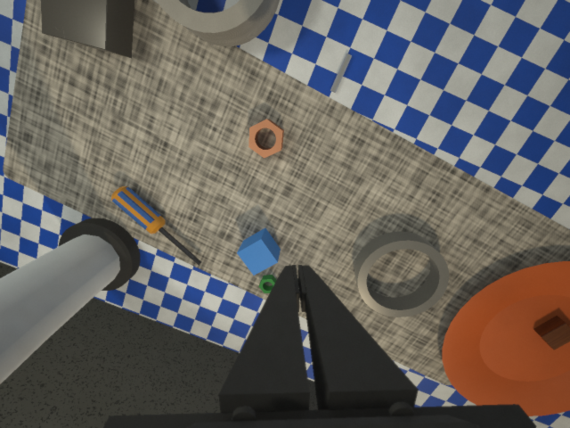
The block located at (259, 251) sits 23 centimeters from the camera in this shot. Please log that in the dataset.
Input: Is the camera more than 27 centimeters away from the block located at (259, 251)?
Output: No.
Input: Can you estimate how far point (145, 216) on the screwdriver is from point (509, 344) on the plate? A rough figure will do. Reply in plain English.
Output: It comes to 35 centimeters.
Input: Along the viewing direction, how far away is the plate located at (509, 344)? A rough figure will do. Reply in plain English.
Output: Depth: 27 centimeters.
